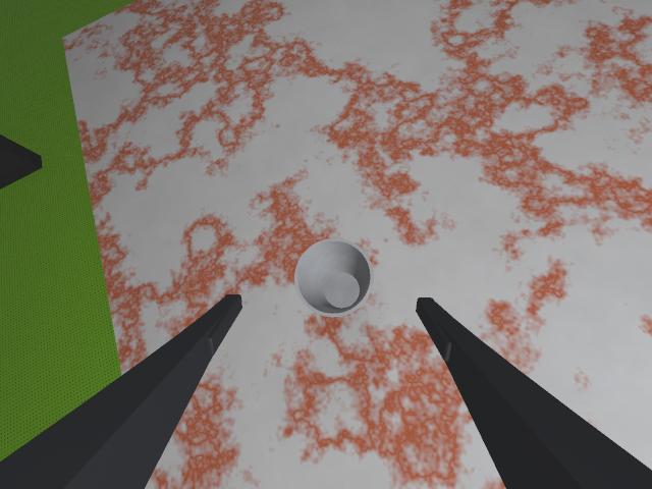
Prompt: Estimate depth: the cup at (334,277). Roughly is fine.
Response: 32 cm

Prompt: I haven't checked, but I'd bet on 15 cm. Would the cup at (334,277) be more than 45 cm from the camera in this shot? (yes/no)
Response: no

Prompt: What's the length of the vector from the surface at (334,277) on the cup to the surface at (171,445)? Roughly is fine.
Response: 27 cm

